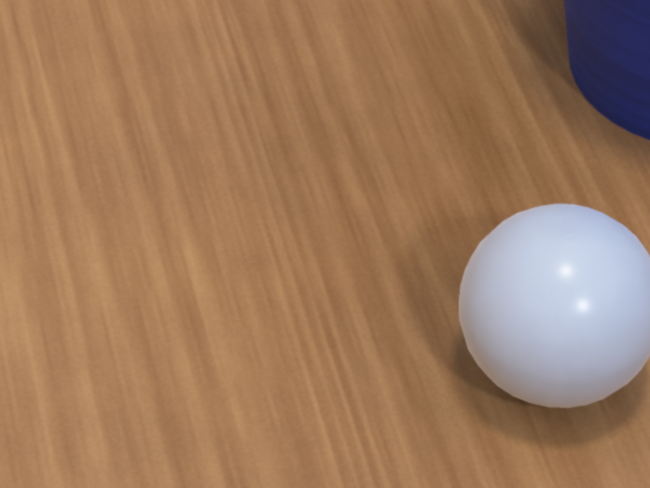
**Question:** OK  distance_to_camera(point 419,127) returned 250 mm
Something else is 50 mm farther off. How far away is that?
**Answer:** 300 mm.

